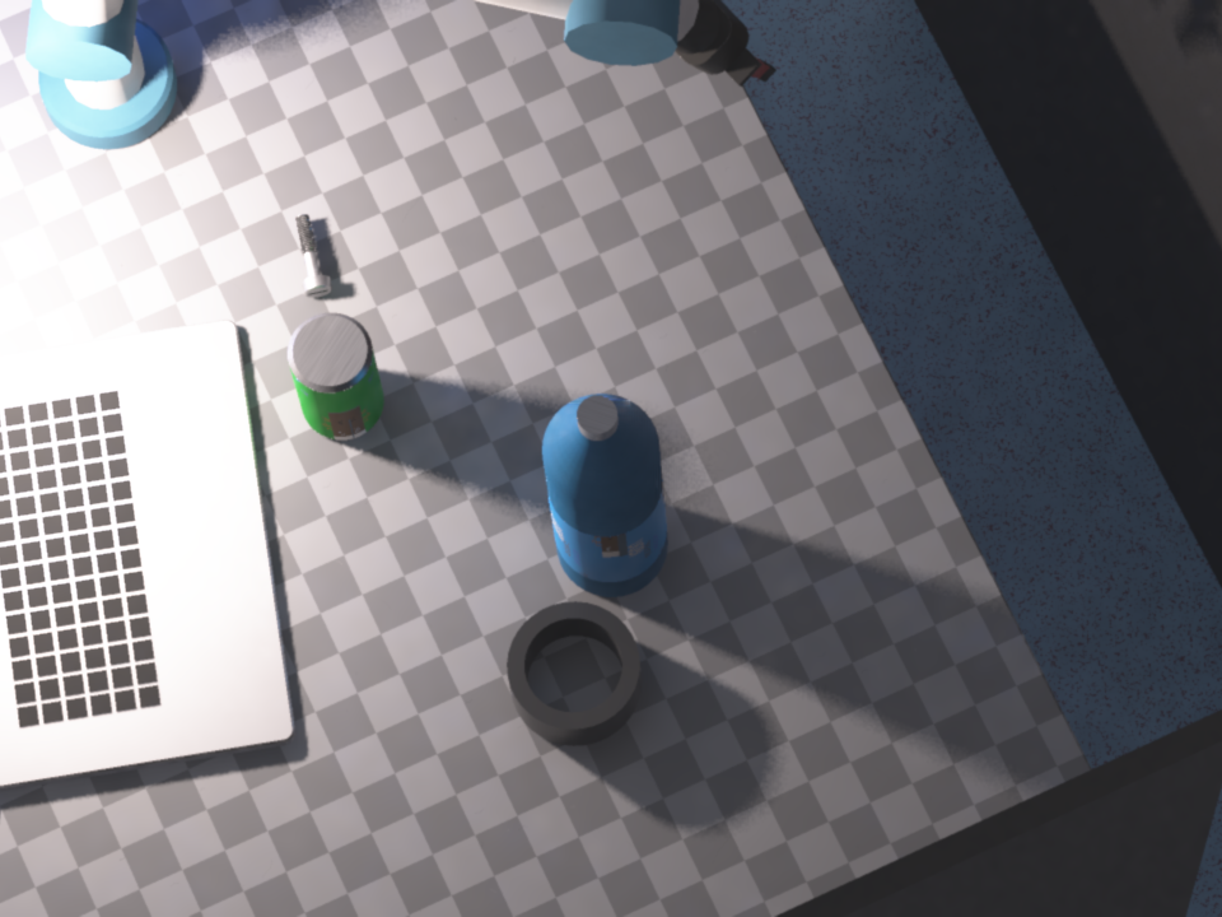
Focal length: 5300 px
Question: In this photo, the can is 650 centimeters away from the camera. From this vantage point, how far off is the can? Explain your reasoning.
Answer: Distance from the camera = 650.0 cm, as given
No estimate is needed, so the answer is 650.0 cm.
